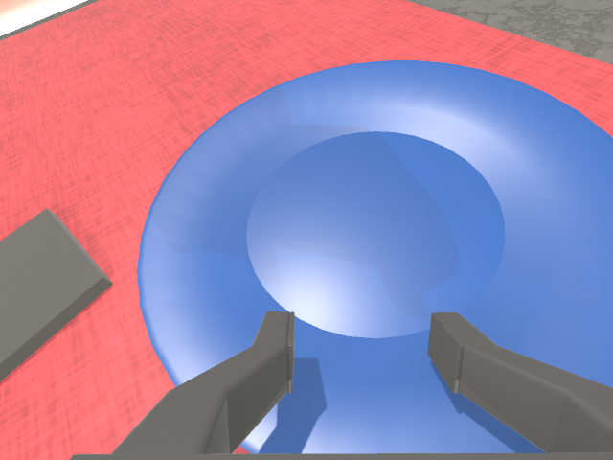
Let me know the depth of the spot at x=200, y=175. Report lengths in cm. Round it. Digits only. 19
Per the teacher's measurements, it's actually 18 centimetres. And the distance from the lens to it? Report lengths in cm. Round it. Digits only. 18
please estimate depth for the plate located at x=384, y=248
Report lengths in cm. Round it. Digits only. 15
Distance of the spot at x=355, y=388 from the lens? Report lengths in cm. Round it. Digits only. 11
